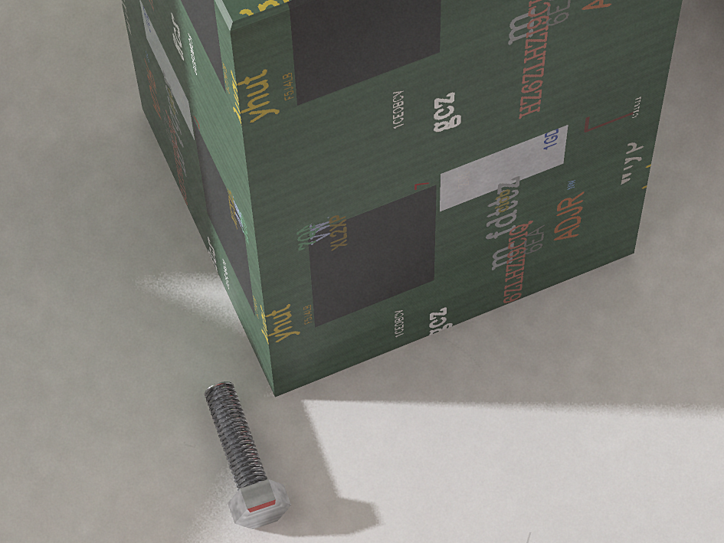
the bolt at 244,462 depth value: 40 centimeters.
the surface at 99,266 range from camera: 43 centimeters.
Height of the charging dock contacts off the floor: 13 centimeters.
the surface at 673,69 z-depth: 45 centimeters.
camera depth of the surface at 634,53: 36 centimeters.
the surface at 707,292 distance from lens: 43 centimeters.
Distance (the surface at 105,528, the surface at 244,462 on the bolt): 3 centimeters.
